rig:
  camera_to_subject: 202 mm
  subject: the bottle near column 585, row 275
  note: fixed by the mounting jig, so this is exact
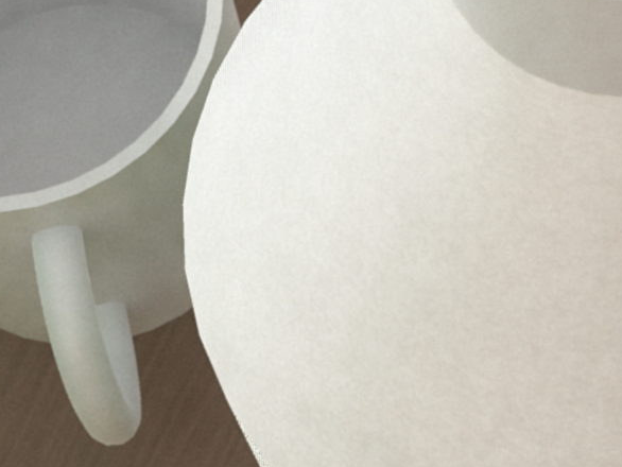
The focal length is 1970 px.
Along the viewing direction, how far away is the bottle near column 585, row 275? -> 202 mm
